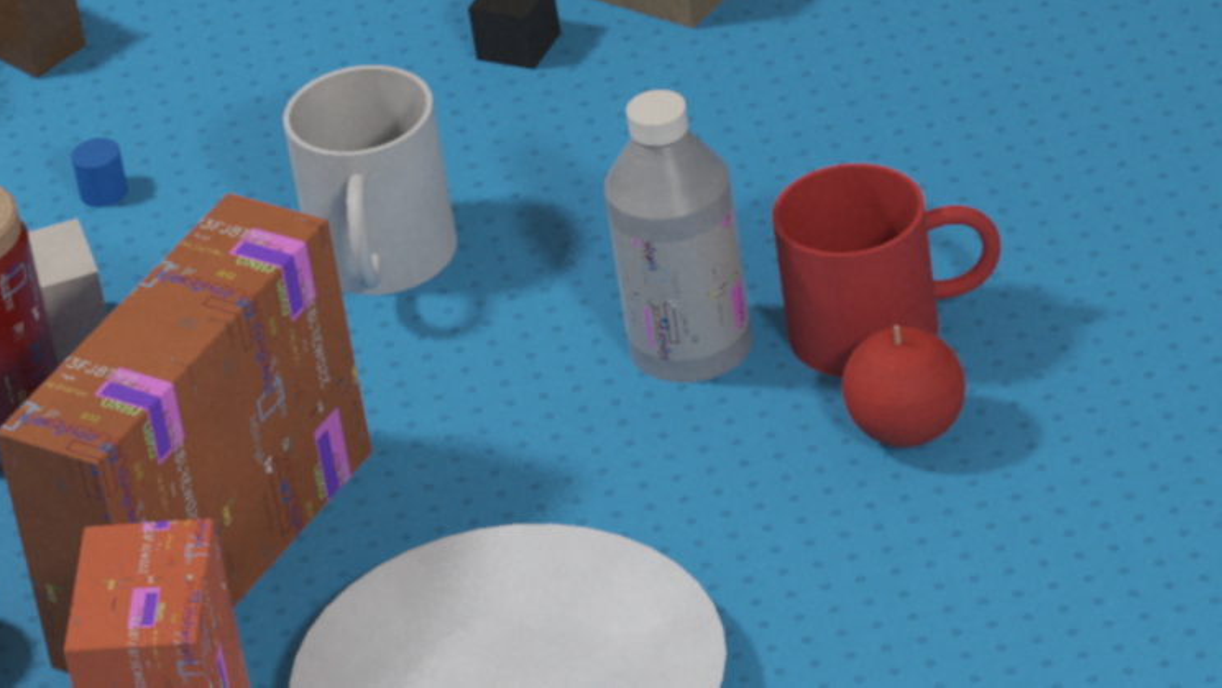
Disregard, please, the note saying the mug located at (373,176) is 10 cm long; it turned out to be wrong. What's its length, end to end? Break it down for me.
Depth ~ 297.5 cm
Edge pixels: (349, 67), (392, 291)
Size in the image = sqrt((392 - 349)**2 + (291 - 67)**2) = 228 px
Focal length ~ 5520 px
Actual size = depth * size in the image / focal length = 297.5 * 228 / 5520 = 12.3 cm
